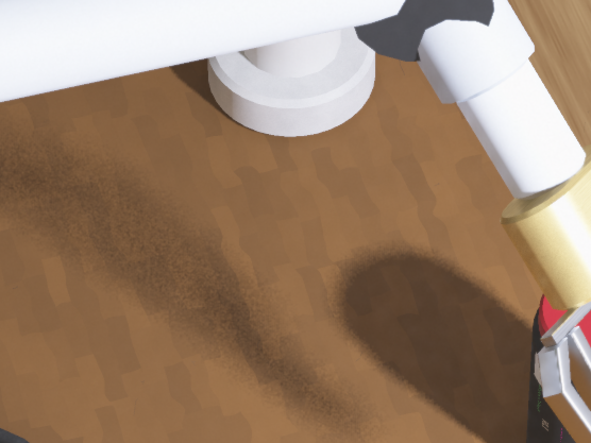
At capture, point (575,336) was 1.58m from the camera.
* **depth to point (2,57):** 1.43m.
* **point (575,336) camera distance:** 1.58m.
